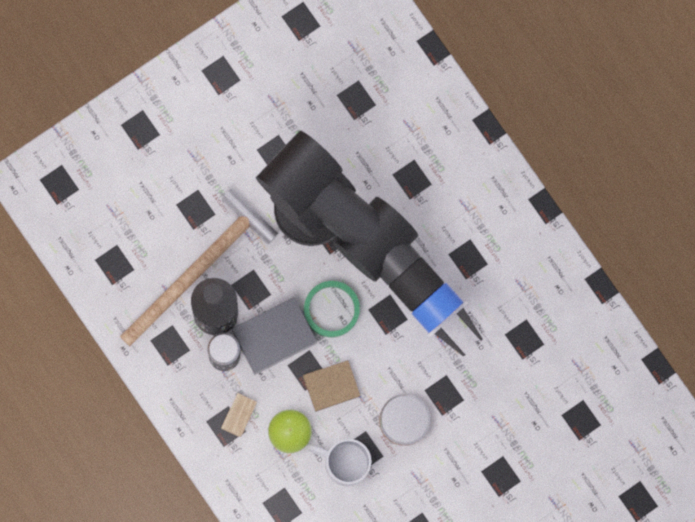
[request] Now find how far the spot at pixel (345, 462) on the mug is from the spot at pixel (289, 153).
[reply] It's about 0.56 metres.
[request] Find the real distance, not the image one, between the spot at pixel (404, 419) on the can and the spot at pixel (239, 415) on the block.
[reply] Roughly 0.28 metres.
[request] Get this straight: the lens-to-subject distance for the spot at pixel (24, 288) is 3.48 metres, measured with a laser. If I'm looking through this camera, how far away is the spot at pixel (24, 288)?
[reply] 3.48 metres.
